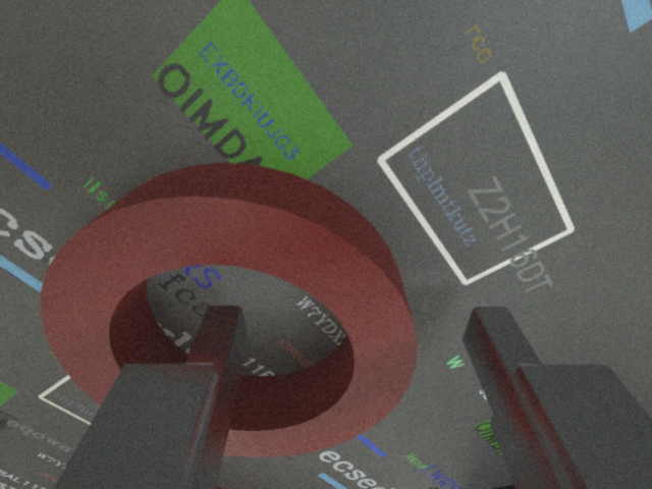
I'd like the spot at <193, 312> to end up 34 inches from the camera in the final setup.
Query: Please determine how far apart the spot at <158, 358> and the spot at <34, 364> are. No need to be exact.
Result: Approximately 3 inches.
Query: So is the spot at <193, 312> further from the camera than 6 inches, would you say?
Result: No.
